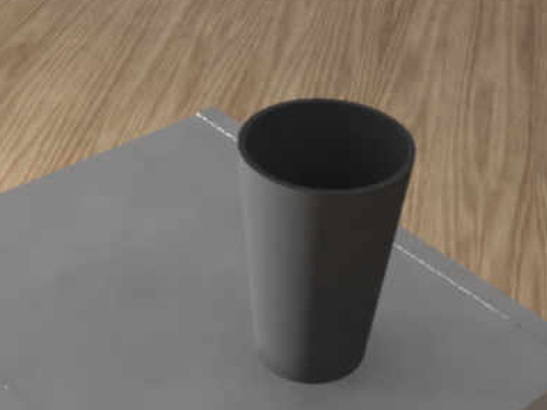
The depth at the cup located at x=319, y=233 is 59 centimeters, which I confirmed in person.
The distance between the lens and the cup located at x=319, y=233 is 59 centimeters.
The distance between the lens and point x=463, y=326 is 71.1 centimeters.
